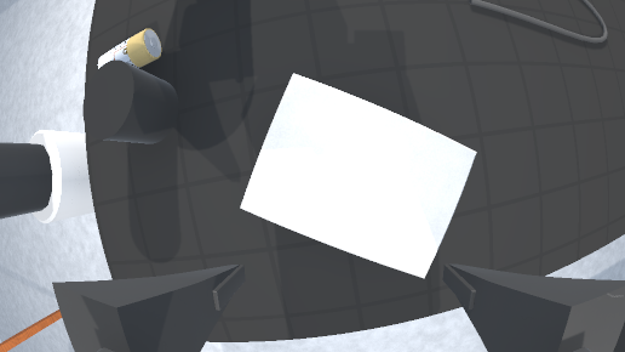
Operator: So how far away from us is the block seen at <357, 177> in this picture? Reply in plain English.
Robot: Measured from the camera, the block seen at <357, 177> is 0.113 m away.
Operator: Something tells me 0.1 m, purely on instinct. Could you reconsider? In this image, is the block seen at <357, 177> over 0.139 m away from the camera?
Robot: No
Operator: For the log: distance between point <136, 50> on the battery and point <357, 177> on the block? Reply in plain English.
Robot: Between point <136, 50> on the battery and point <357, 177> on the block, the distance is 0.181 m.
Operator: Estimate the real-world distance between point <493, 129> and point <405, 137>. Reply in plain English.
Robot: The 3D distance between point <493, 129> and point <405, 137> comes to 0.108 m.
